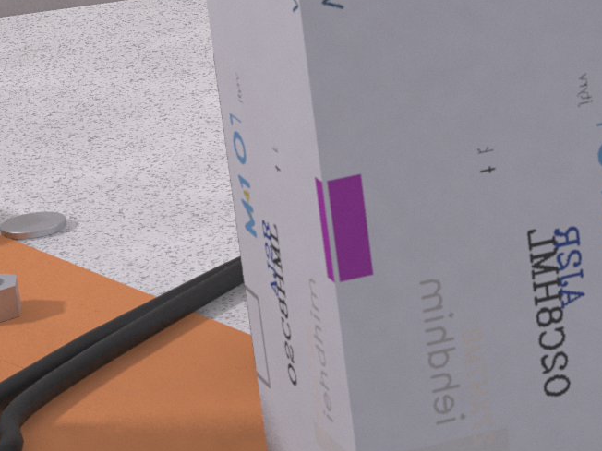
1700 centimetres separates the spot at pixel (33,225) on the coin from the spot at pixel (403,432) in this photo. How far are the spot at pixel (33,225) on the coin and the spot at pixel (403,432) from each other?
Roughly 30 centimetres. The 1700 centimetres figure must have the wrong number or unit.
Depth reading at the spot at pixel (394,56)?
57 centimetres.
